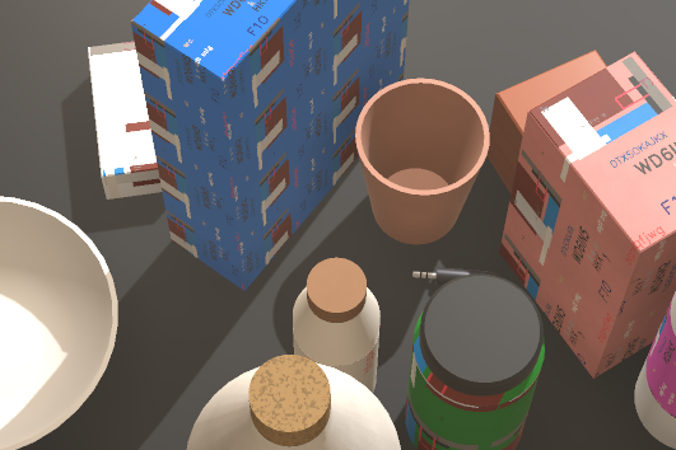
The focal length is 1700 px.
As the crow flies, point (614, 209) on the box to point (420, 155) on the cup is 20cm.
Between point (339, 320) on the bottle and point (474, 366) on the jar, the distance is 7cm.
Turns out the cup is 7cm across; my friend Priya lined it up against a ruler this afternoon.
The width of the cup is 7cm.
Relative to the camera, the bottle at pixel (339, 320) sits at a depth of 84cm.
